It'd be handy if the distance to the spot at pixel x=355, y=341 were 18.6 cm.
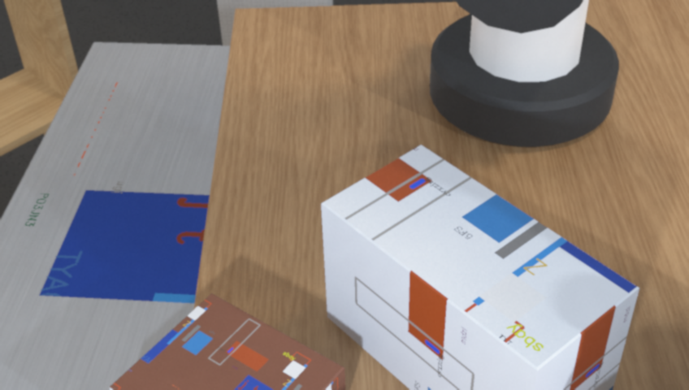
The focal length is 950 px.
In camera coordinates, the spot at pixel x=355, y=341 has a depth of 48.5 cm.
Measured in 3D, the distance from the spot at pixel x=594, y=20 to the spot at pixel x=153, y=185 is 35.1 cm.
